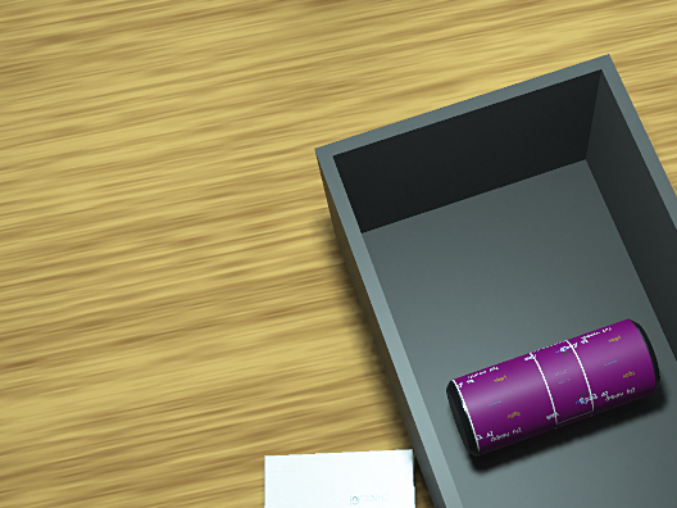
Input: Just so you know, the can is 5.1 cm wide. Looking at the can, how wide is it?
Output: 5.1 cm.
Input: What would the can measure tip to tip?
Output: 13.6 cm.
